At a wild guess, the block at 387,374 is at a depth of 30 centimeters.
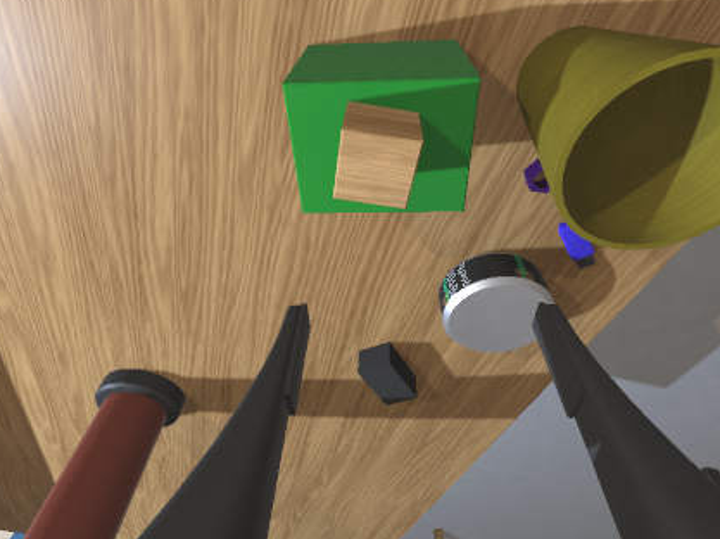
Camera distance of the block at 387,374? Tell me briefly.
It's roughly 38.9 centimeters from the lens.
